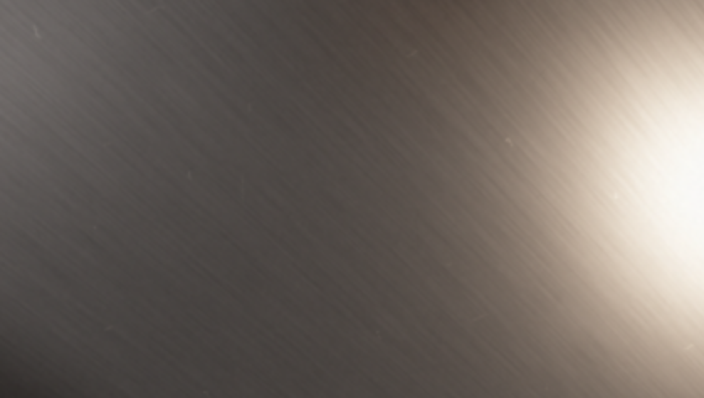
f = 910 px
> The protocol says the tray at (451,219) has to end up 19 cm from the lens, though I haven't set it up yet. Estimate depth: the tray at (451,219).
21 cm
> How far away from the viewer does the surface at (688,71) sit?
19 cm
